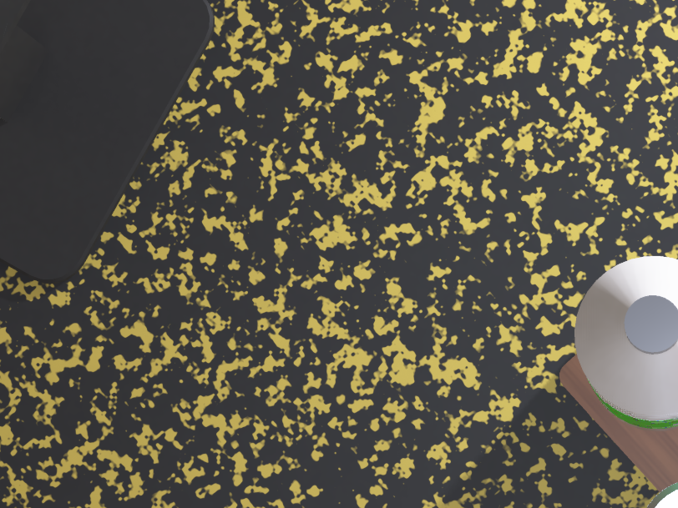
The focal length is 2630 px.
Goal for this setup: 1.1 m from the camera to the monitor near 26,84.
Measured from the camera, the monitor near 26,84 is 1.7 m away.
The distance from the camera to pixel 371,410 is 1.7 m.
